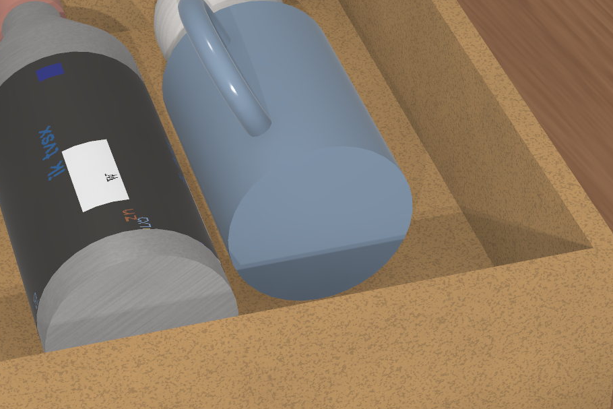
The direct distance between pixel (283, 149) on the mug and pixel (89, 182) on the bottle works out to 3 in.
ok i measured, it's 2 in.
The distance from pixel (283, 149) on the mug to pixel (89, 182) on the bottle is 2 in.
